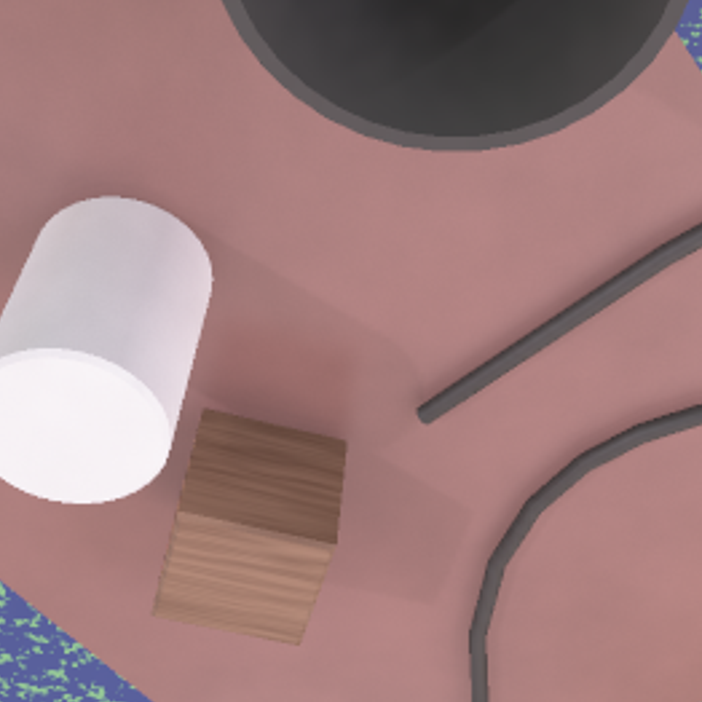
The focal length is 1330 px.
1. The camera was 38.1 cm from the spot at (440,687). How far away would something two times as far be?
That would be 76.2 cm.
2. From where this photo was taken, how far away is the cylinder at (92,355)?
That's 24.5 cm.
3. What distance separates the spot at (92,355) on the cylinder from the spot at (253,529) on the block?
6.8 cm
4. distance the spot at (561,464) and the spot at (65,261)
13 cm
